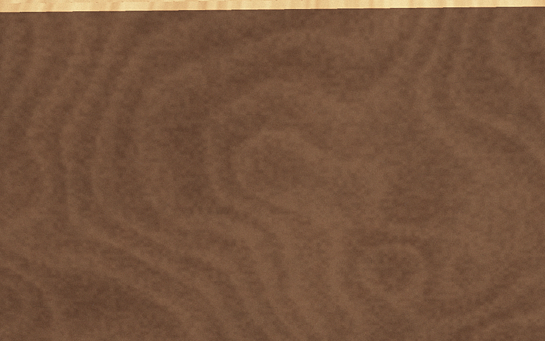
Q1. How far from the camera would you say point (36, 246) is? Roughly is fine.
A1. 25 inches

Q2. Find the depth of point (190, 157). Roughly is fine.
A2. 24 inches

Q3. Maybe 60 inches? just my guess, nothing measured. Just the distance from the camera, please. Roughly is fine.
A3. 24 inches

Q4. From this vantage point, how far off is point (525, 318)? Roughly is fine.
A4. 25 inches

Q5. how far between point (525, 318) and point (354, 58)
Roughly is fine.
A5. 6 inches

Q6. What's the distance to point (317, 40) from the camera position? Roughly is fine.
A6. 23 inches

